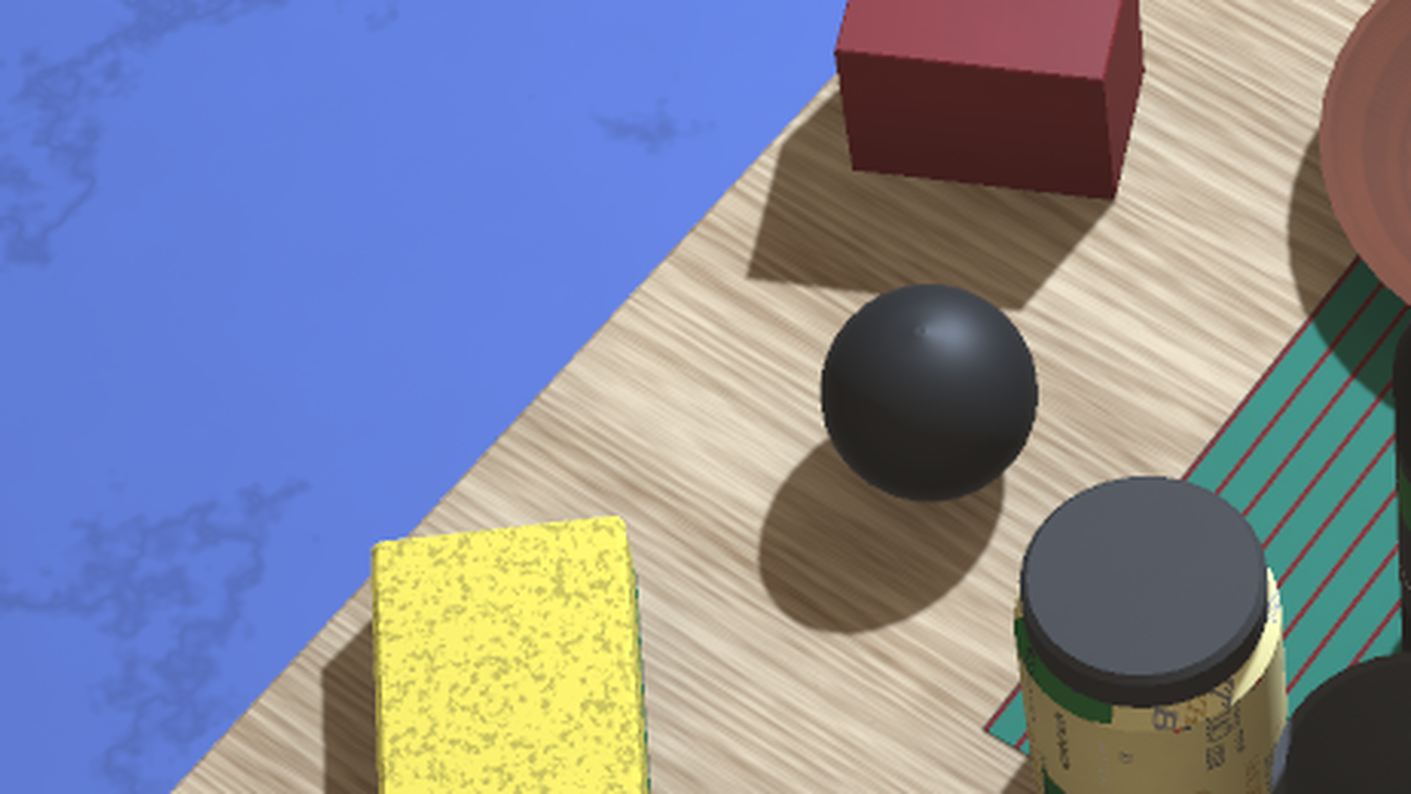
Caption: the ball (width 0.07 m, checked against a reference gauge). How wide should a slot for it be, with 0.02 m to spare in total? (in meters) 0.09 m.
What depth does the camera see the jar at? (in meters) 1.81 m.
